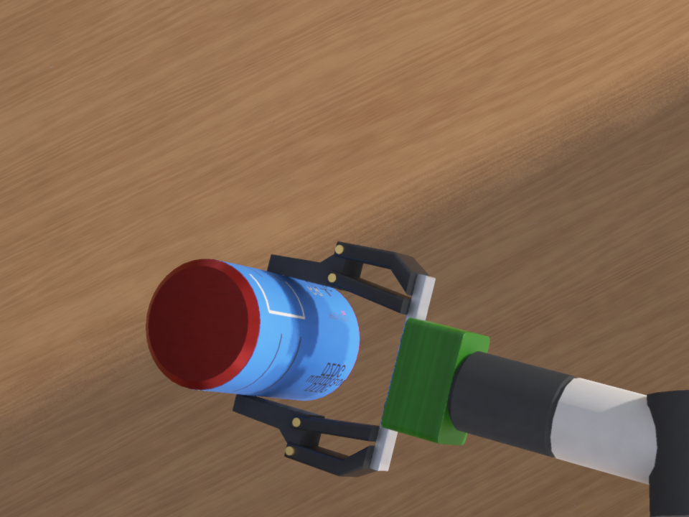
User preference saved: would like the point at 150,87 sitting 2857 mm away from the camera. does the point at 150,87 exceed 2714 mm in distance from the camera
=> nope
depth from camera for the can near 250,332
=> 993 mm
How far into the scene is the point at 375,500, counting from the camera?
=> 2054 mm
